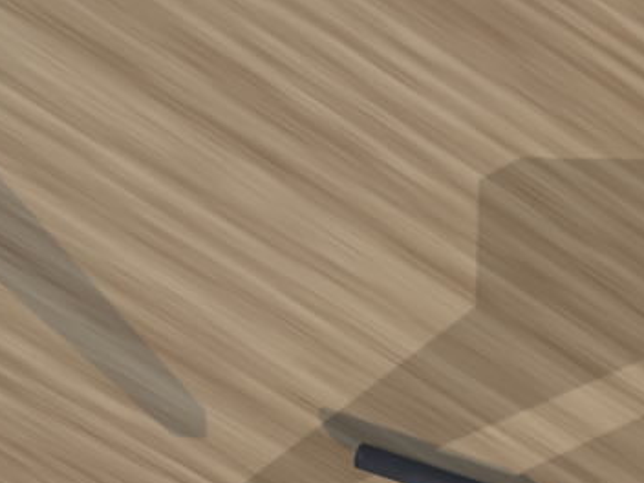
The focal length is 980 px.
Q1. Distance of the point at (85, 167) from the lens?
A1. About 4.7 inches.

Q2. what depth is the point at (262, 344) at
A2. About 5 inches.

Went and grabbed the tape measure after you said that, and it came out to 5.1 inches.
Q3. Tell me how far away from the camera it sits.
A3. 5.1 inches.

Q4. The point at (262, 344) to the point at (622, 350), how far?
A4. About 1.8 inches.

